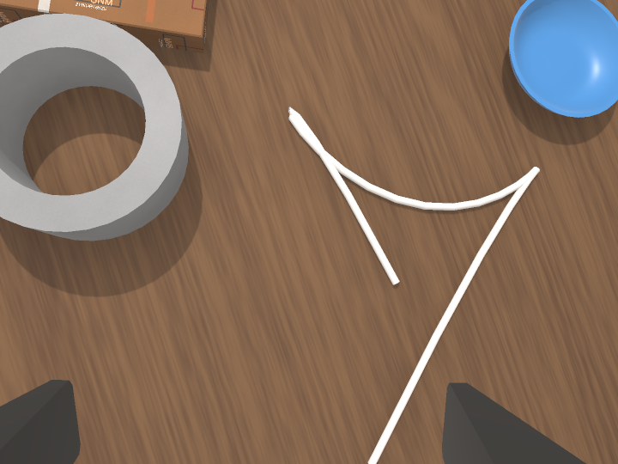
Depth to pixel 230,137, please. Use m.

0.298 meters

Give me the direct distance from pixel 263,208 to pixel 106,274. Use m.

0.1 meters

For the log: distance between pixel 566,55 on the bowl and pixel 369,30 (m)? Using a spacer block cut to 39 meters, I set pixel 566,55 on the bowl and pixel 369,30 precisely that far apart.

It looks closer to 0.147 meters, so I'd double-check that 39 meters.

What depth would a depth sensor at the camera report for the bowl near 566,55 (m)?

0.343 meters

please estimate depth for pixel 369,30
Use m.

0.322 meters

